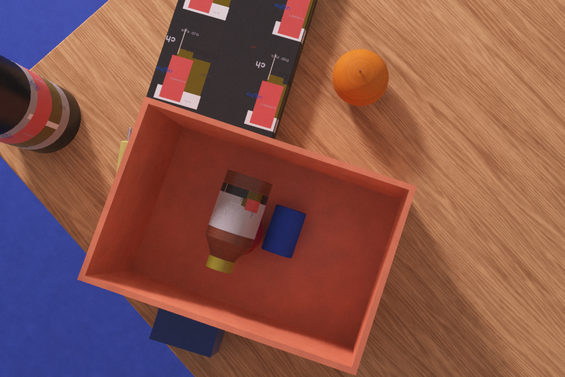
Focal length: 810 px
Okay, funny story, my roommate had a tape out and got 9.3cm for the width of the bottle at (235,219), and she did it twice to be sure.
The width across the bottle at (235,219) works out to 9.3cm.
